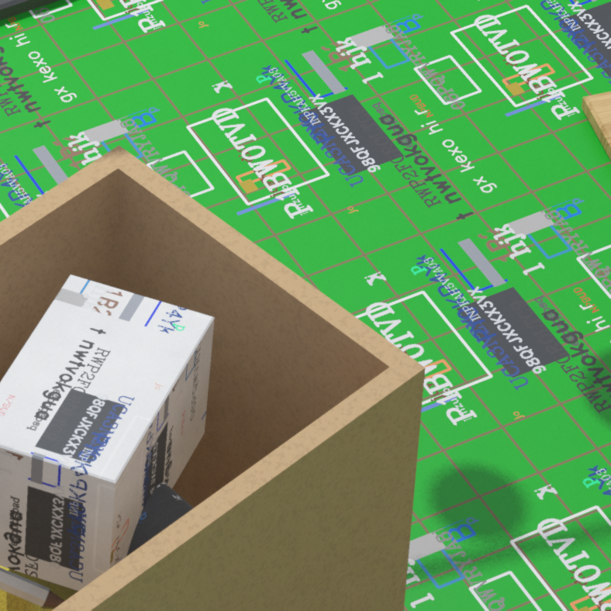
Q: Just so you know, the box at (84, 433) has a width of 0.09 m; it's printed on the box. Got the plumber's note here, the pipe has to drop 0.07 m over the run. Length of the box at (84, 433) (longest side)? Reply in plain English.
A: 0.15 m end to end.
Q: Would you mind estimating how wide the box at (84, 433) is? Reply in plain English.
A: 0.09 m wide.
